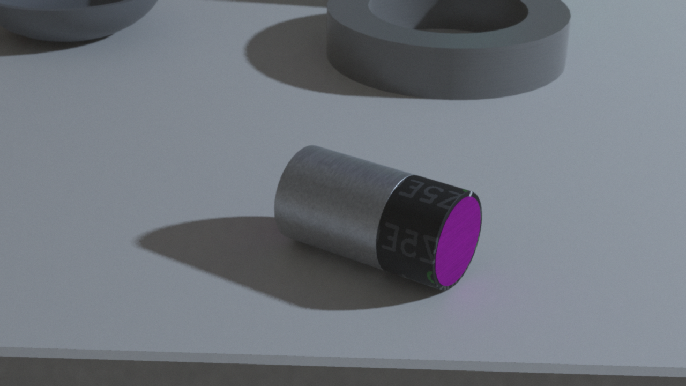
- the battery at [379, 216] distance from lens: 38cm.
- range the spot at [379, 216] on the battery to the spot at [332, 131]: 12.6cm.
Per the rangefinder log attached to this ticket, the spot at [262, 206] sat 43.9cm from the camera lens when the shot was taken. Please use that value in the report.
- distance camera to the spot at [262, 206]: 43.9cm.
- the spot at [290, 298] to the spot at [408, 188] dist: 5.1cm.
